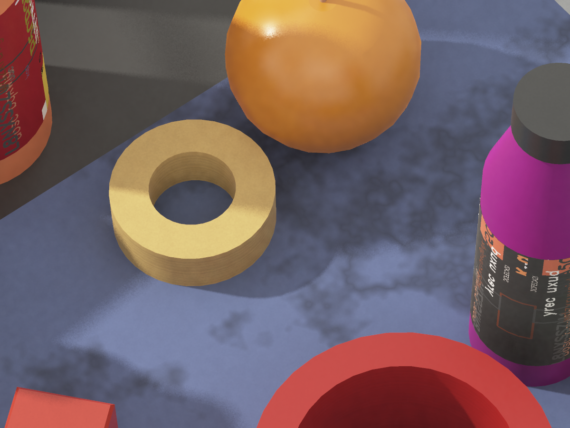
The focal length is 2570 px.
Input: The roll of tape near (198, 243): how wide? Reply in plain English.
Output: About 0.06 meters.
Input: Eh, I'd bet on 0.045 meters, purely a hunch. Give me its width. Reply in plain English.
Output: Around 0.06 meters, I'd say.
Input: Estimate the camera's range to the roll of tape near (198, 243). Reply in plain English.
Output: Depth: 0.927 meters.
